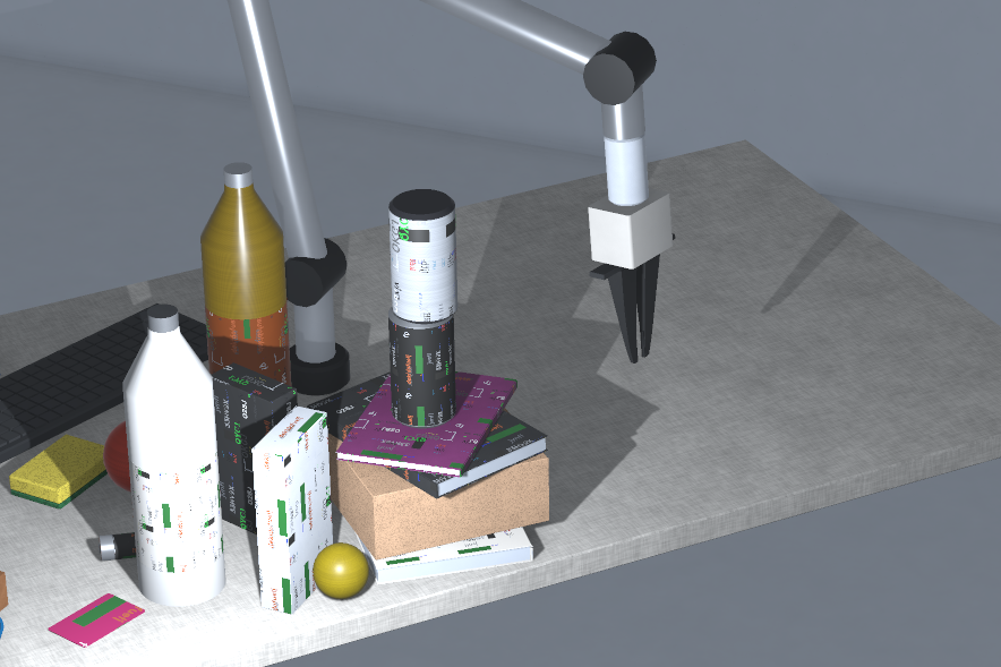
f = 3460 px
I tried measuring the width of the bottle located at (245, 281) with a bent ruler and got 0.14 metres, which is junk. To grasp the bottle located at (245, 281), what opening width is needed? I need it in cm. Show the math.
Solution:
Depth ≈ 366.3 cm
Edges: (203, 277), (285, 272)
Span in the image = √((285 − 203)² + (277 − 272)²) = 82 px
Physical span = depth × span in the image ÷ focal length = 366.3 × 82 ÷ 3460 = 8.7 cm
